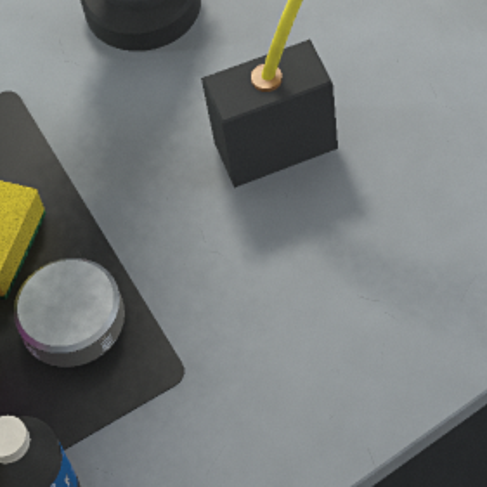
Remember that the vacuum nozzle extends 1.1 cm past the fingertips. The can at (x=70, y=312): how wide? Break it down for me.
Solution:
Distance ~ 119.2 cm
Opposite edges: (21, 336), (117, 288)
Span in the image = sqrt((117 - 21)**2 + (336 - 288)**2) = 107 px
Focal length ~ 1480 px
True span = distance * span in the image / focal length = 119.2 * 107 / 1480 = 8.6 cm
